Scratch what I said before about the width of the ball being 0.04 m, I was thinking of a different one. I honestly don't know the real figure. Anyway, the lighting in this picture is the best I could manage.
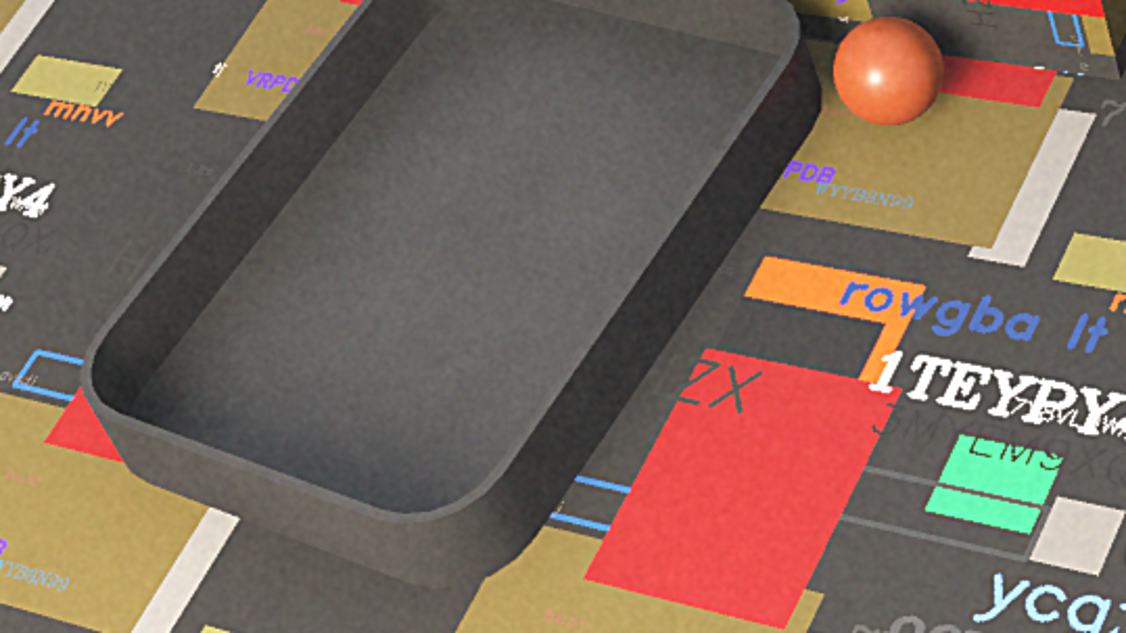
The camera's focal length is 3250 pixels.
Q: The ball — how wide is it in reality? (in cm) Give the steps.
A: Distance ≈ 126.2 cm
Opposite edges: (834, 71), (943, 71)
Size in the image = 943 − 834 = 109 px
True size = distance × size in the image / focal length = 126.2 × 109 / 3250 = 4.2 cm
